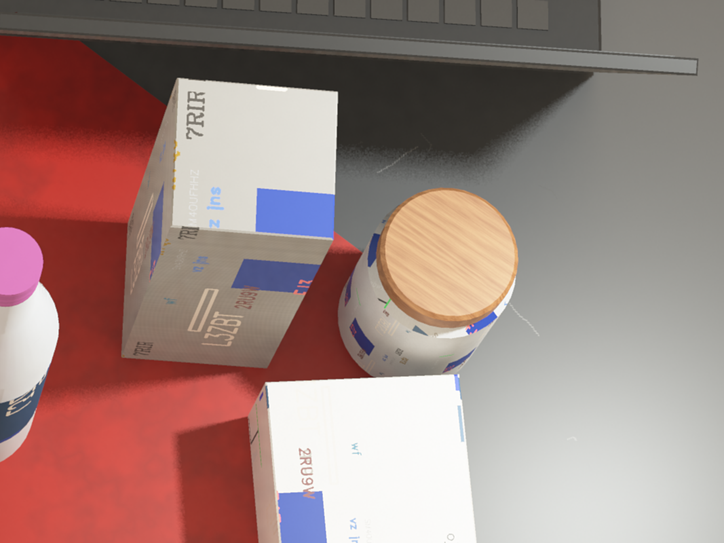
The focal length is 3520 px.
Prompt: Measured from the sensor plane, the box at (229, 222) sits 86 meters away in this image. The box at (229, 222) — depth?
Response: I think there's been a mix-up: it looks like 1.54 meters, not 86 meters.

